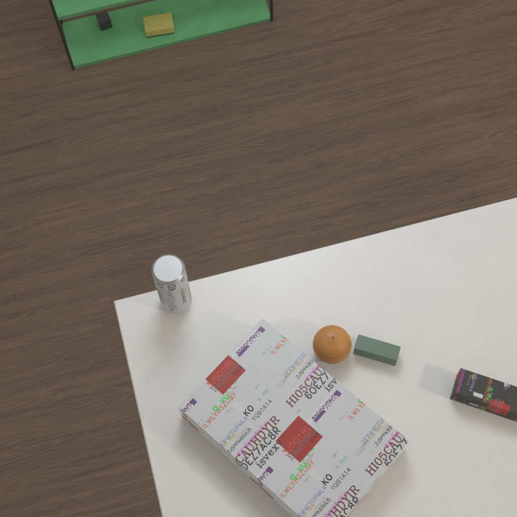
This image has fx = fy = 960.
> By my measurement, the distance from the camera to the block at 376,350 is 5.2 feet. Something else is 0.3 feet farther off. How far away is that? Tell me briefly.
It works out to 5.5 feet.
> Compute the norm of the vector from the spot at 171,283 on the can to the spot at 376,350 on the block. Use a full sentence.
A string stretched from the spot at 171,283 on the can to the spot at 376,350 on the block would measure 1.2 feet.
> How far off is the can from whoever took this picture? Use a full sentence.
Seen from the camera, the can lies at a depth of 5 feet.
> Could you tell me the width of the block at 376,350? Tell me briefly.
The width of the block at 376,350 is 0.1 feet.
